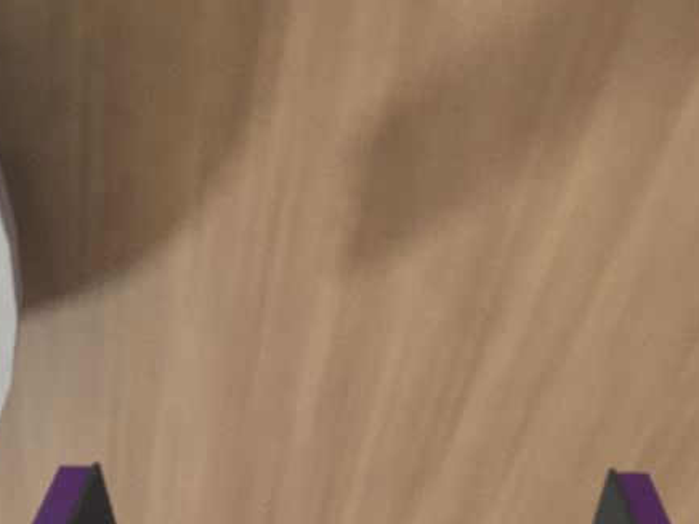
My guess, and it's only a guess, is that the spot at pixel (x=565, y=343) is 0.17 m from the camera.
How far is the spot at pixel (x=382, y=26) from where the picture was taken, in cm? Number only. 10.4
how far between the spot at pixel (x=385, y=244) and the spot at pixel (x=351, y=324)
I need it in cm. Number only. 1.8
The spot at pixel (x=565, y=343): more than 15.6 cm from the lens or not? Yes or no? No
